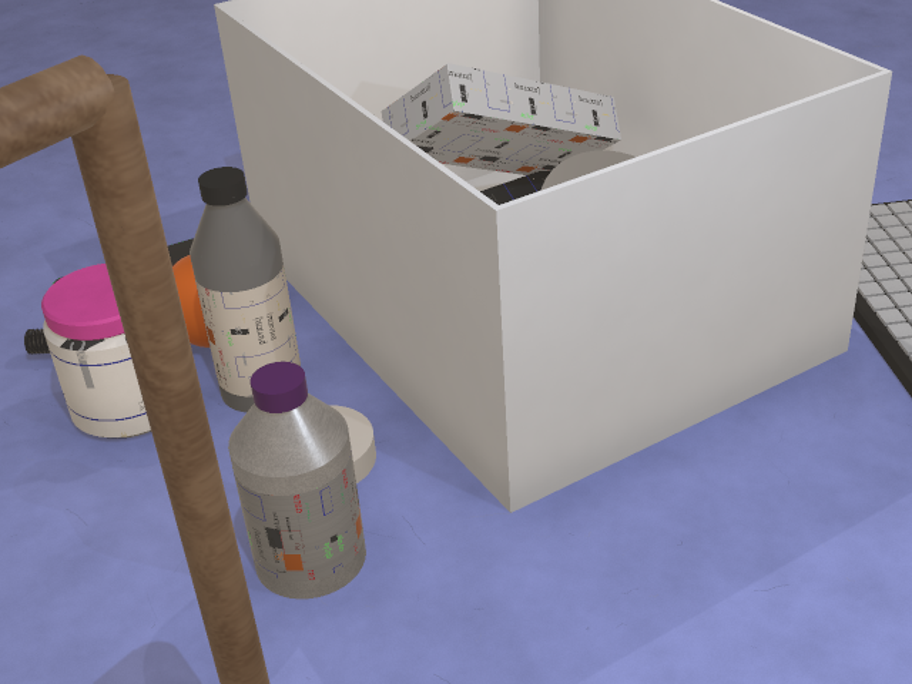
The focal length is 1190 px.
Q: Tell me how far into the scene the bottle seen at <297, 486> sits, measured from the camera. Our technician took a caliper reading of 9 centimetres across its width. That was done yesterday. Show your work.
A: Physical span ≈ 9.0 cm (from the question)
Opposite edges: (238, 491), (354, 468)
Span in pixels = √((354 − 238)² + (491 − 468)²) = 118 px
Distance from the camera = focal length × physical span ÷ span in pixels = 1190 × 9.0 ÷ 118 = 90.8 cm
